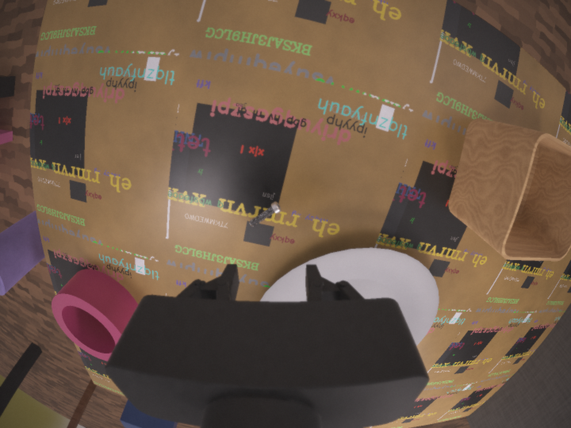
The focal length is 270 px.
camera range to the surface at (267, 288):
256 mm
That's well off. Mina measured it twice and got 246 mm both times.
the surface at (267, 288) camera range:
246 mm
